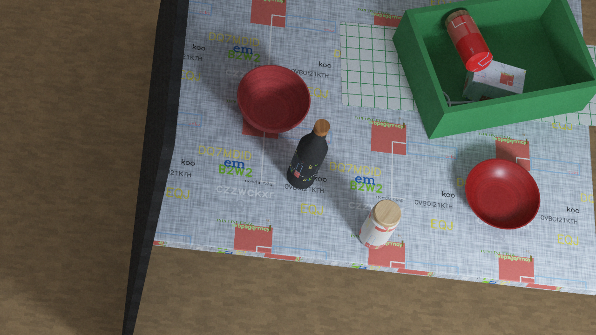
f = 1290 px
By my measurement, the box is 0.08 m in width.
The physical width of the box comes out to 0.08 m.
